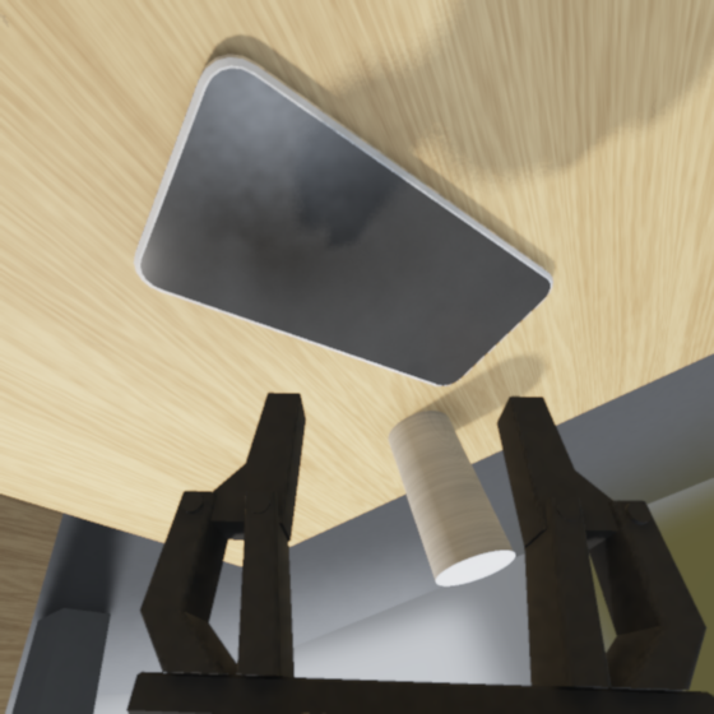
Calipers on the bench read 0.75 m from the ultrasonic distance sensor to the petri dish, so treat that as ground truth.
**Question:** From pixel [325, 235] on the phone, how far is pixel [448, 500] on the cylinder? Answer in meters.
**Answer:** 0.143 m

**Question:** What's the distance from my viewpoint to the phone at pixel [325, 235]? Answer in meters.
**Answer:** 0.14 m

